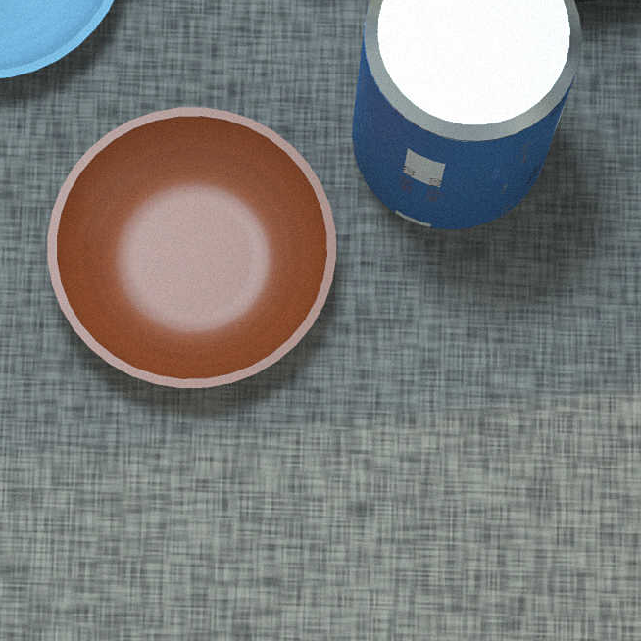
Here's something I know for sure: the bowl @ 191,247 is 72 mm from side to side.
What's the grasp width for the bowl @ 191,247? 72 mm.
